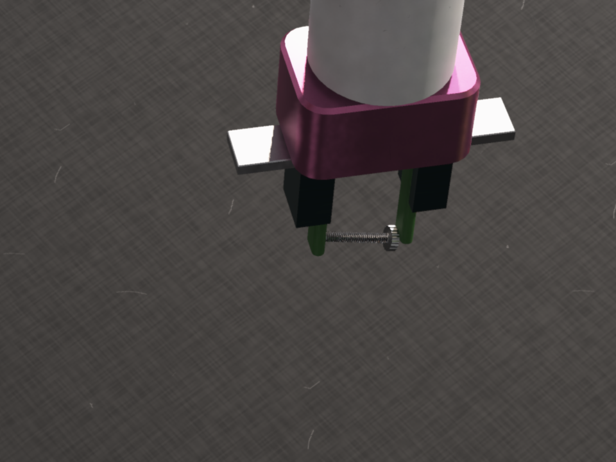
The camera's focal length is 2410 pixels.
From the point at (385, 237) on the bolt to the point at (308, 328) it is 39cm.
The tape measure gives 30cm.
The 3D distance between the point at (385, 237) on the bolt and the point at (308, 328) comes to 30cm.
